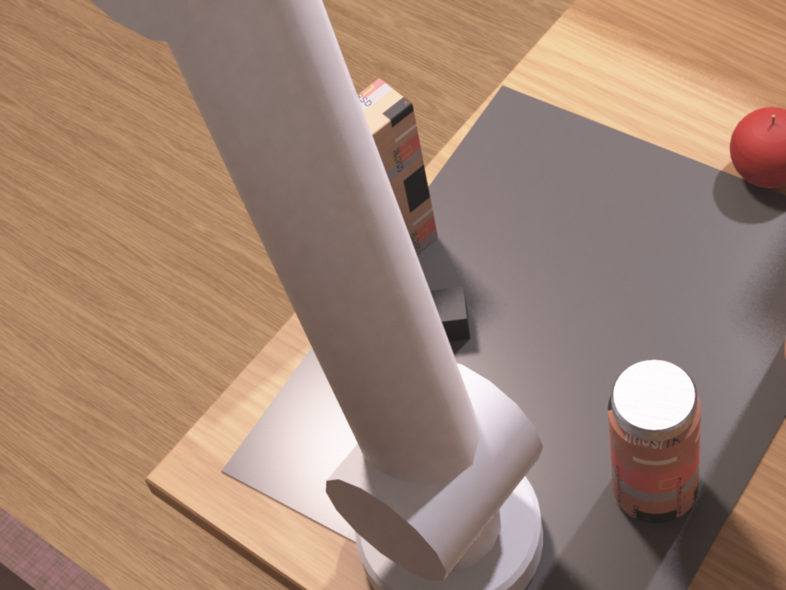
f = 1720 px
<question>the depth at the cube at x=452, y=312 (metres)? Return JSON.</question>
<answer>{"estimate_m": 1.4}</answer>
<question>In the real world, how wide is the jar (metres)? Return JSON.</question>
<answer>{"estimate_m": 0.06}</answer>
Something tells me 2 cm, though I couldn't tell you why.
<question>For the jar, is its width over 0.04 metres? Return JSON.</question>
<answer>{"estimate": true}</answer>
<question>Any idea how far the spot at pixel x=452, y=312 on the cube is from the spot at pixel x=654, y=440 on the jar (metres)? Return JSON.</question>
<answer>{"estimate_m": 0.26}</answer>
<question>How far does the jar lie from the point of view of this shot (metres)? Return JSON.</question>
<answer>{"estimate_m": 1.2}</answer>
